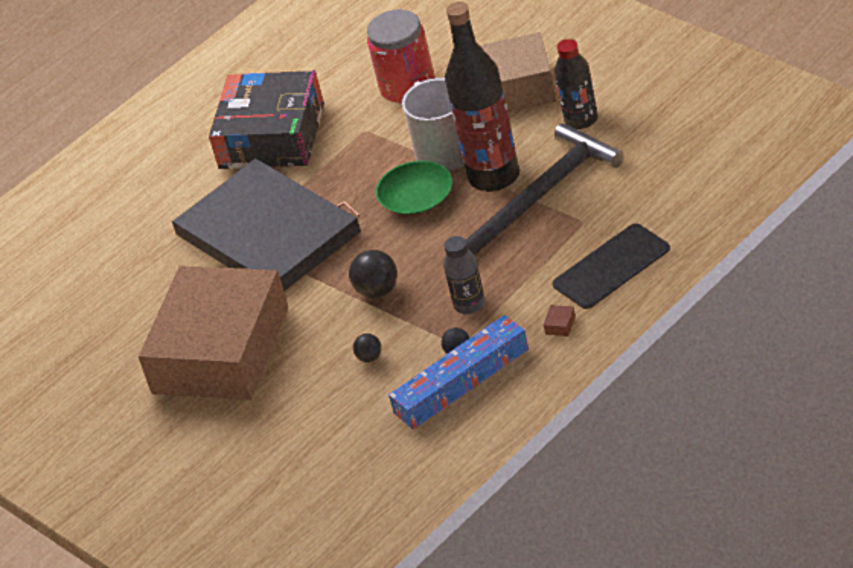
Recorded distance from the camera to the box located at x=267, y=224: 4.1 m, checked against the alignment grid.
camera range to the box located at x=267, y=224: 4.1 m
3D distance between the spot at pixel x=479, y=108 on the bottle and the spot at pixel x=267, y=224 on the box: 0.4 m
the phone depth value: 3.9 m
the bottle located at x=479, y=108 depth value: 4 m
